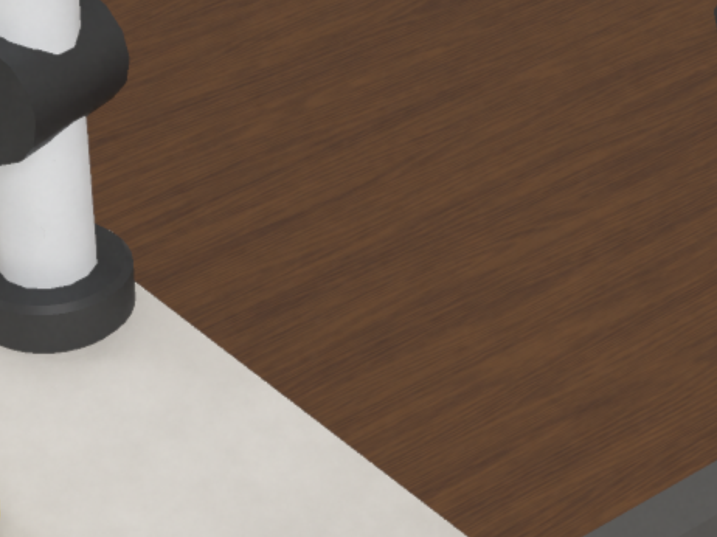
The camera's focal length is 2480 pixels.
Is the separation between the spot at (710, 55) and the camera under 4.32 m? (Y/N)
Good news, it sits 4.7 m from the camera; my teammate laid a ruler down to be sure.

N.

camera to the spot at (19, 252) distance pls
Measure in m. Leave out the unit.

1.91

